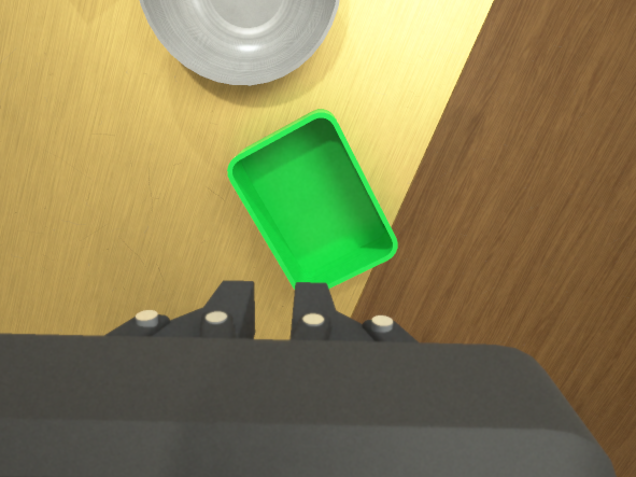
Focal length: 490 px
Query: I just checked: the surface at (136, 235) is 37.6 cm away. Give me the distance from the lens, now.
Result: Depth: 37.6 cm.
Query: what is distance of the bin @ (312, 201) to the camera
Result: Depth: 36.6 cm.
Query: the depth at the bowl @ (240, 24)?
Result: 32.8 cm.
